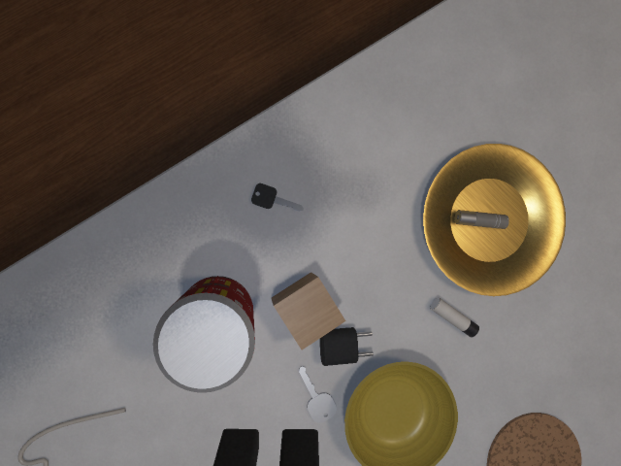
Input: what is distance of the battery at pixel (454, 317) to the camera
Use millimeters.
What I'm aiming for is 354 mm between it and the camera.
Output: 425
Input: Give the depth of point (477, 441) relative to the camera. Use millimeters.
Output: 444
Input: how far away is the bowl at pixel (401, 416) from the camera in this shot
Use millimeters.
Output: 428
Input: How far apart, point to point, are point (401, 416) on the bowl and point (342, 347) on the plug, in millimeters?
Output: 98
